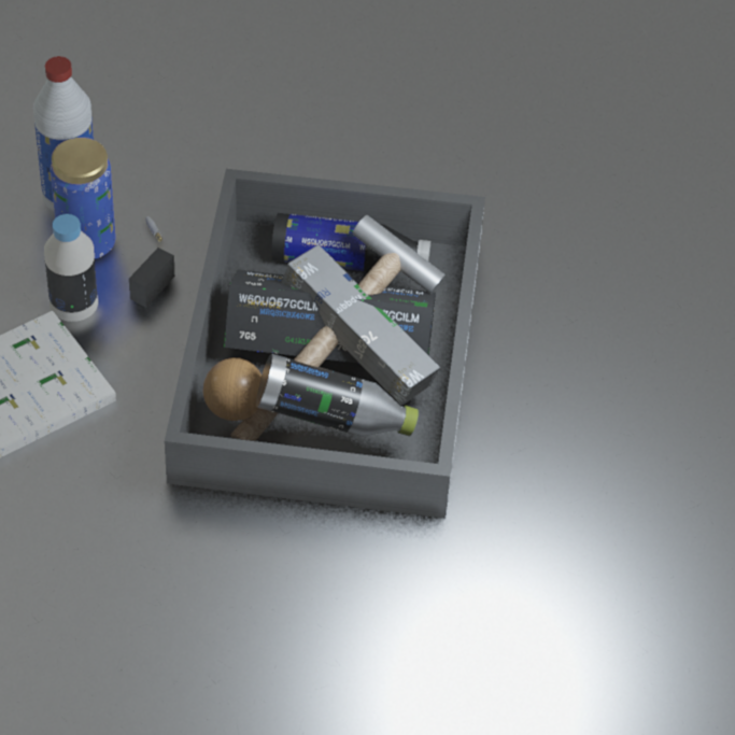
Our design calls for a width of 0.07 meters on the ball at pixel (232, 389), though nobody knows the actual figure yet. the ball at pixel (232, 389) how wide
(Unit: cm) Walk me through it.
Depth ≈ 246.2 cm
Opposite edges: (203, 389), (257, 389)
Apparent size = 257 - 203 = 54 px
Focal length ≈ 2320 px
Physical size = depth · apparent size / focal length = 246.2 · 54 / 2320 = 5.7 cm
